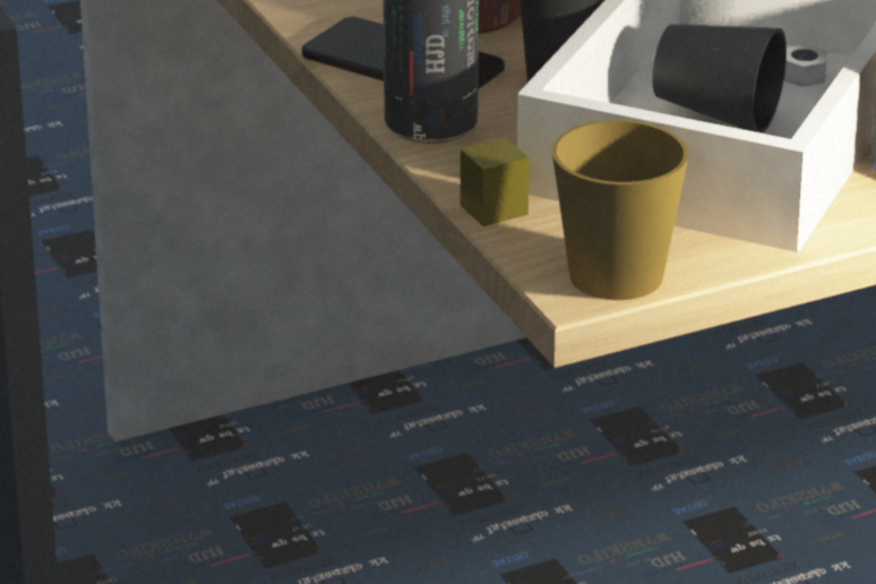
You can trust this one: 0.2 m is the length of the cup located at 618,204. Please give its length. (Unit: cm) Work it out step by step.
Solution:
Actual size: about 20.0 cm (from the question)
So the length is 20.0 cm.
